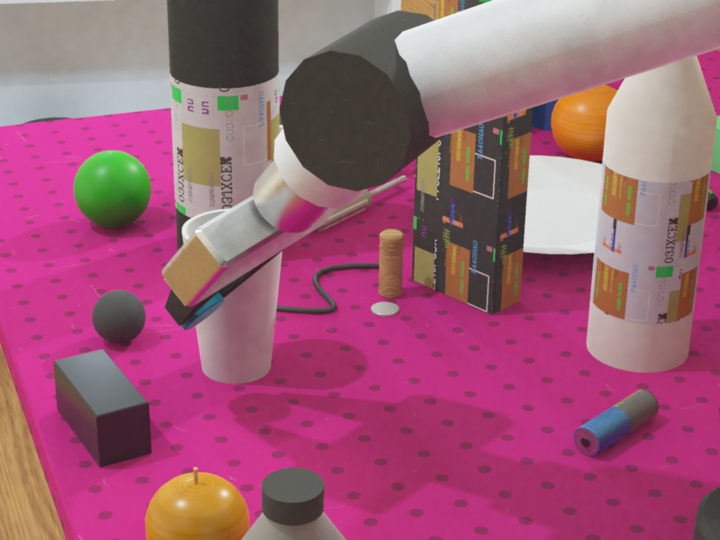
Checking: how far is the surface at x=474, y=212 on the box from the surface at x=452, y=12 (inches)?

14.8

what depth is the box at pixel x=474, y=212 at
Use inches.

46.4

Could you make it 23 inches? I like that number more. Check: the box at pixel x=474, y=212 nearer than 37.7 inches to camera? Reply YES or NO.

NO

